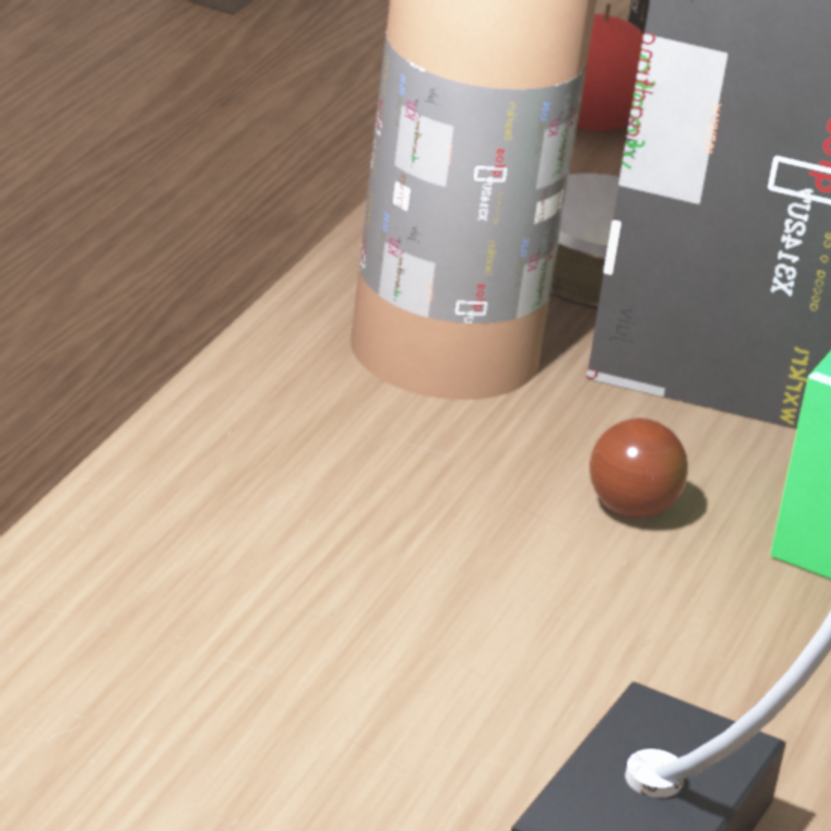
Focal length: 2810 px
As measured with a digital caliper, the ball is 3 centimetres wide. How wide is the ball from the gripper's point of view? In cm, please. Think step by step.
Actual span = 3.0 cm (from the question)
Answer: 3.0 cm
